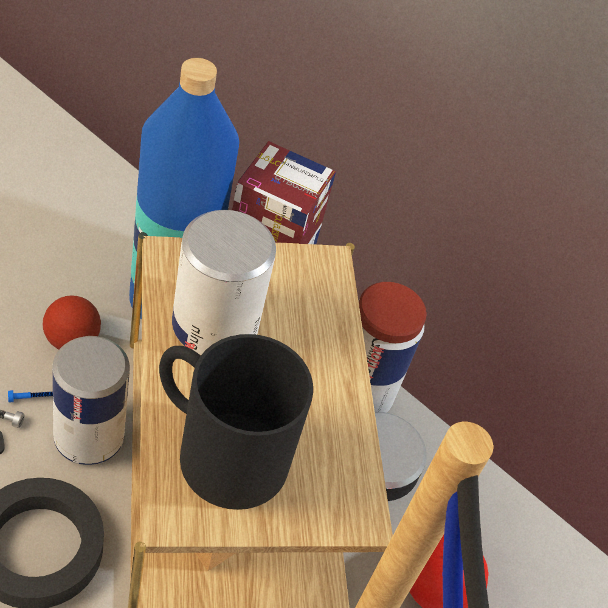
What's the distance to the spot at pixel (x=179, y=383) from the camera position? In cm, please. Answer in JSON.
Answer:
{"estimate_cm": 88.3}
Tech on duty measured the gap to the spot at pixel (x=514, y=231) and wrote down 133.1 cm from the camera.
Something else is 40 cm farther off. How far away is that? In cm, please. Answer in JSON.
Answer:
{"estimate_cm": 173.1}
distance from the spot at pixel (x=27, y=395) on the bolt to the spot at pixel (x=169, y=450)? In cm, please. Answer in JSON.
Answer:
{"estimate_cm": 25.4}
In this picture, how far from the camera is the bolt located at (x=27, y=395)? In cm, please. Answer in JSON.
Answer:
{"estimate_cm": 103.8}
